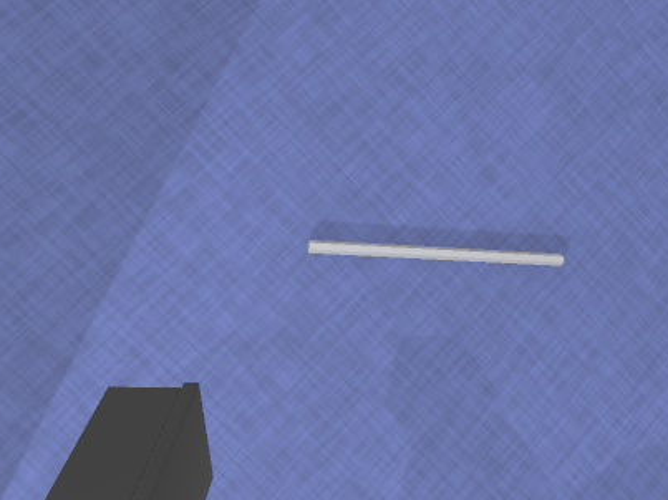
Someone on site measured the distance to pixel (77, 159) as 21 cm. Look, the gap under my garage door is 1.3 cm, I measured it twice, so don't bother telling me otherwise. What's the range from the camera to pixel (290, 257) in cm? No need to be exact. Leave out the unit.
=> 22
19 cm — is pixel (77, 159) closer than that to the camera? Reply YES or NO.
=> NO
